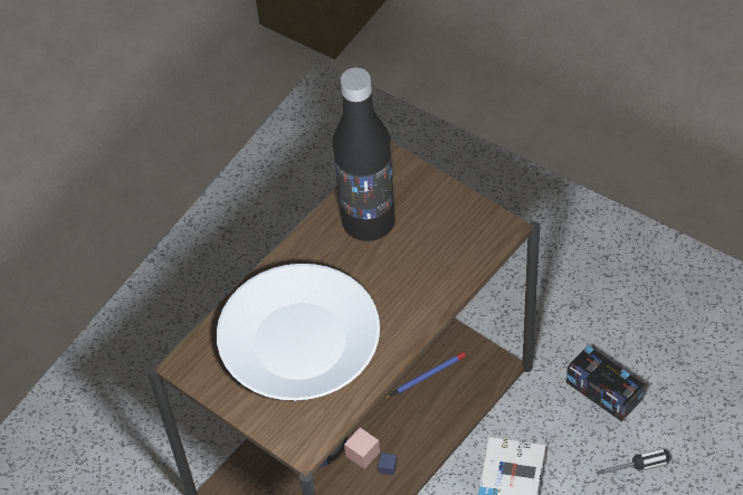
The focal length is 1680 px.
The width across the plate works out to 17 cm.
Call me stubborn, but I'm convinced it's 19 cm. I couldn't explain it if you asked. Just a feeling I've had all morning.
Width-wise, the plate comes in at 17 cm.
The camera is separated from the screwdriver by 202 cm.
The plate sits 179 cm from the camera.
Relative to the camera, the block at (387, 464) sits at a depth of 202 cm.
